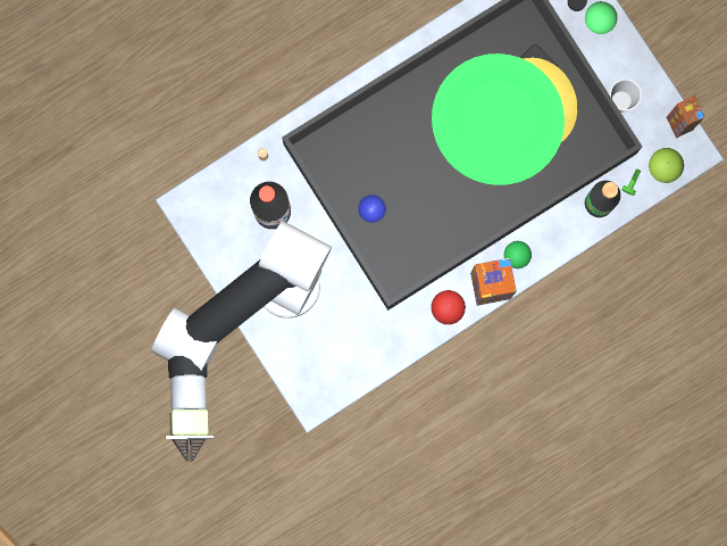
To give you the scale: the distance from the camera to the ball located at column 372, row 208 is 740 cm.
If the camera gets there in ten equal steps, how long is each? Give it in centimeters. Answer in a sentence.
It works out to 74 cm.

